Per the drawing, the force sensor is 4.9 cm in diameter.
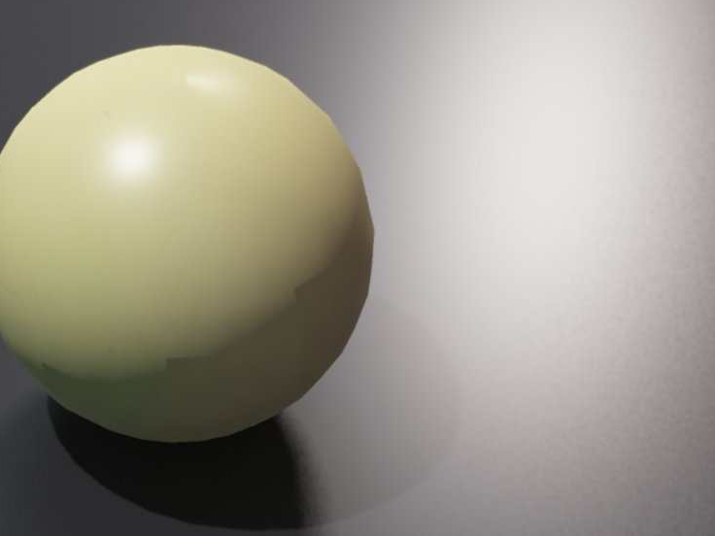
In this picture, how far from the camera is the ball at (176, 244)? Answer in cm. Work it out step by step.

Actual span: about 4.5 cm
Edges: (0, 154), (353, 331)
Apparent span = sqrt((353 - 0)^2 + (331 - 154)^2) = 395 px
Focal length: about 2010 px
Distance from the camera = focal length * actual span / apparent span = 2010 * 4.5 / 395 = 22.9 cm
